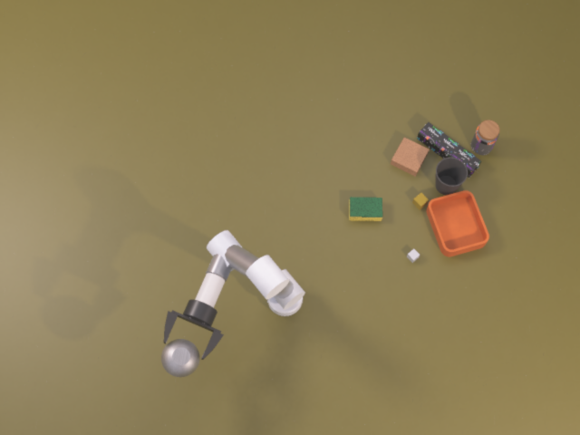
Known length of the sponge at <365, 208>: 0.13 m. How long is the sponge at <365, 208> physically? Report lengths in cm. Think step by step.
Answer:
True size = 13.0 cm (as stated)
There's nothing to calculate: the length is 13.0 cm.
